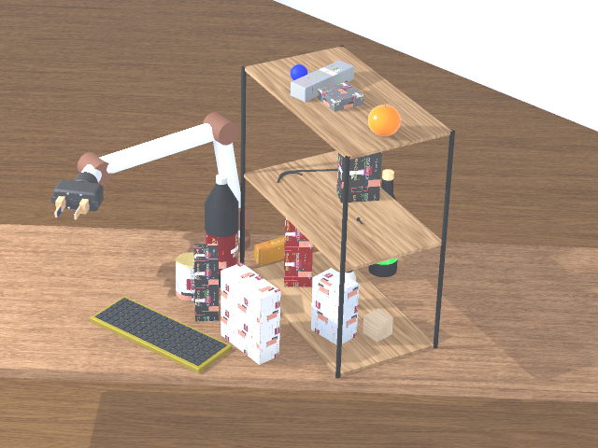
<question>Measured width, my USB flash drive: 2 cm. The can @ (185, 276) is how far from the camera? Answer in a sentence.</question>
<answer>The distance from the camera to the can @ (185, 276) is 435 cm.</answer>
